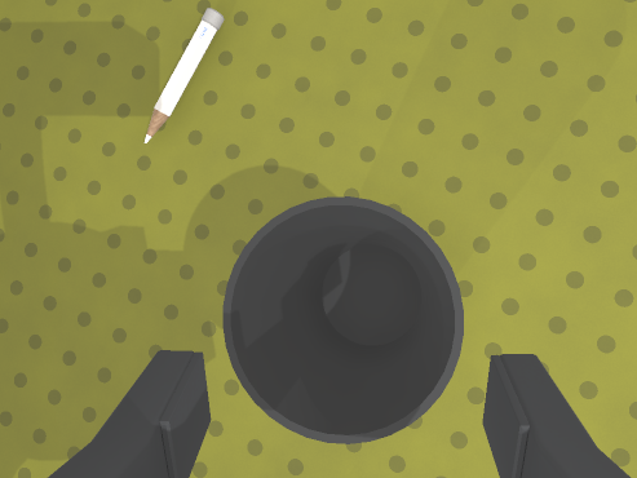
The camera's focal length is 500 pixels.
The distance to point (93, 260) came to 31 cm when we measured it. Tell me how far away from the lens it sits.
31 cm
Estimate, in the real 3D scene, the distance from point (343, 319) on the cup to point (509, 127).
14 cm
